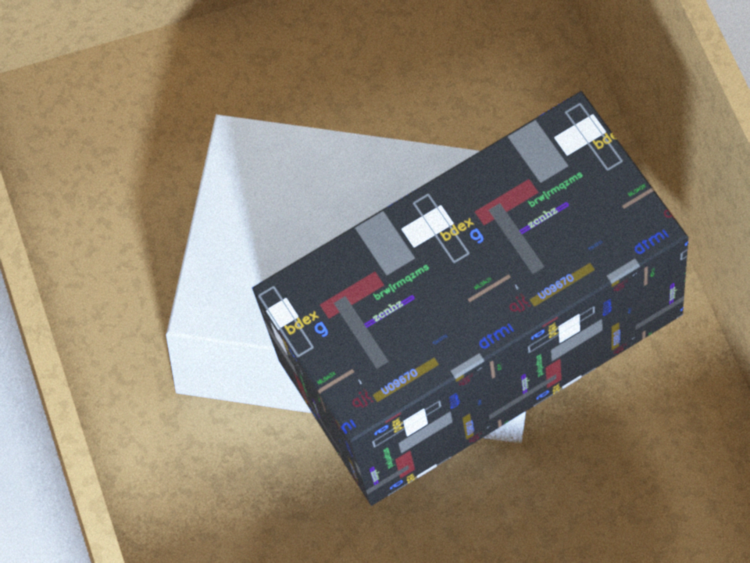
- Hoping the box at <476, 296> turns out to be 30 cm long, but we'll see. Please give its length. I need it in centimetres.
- Maybe 14.2 cm.
